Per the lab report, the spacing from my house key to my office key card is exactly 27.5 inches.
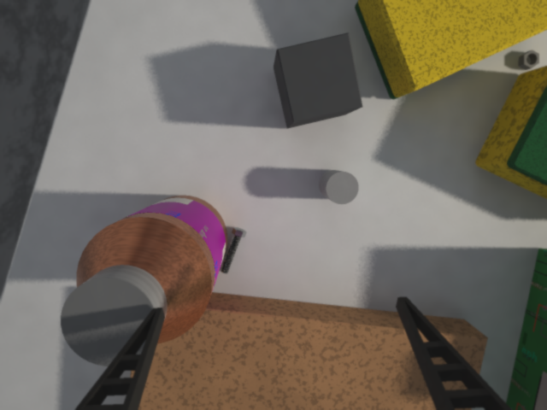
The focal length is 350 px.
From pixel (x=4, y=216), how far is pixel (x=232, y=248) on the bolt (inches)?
Approximately 22.9 inches.

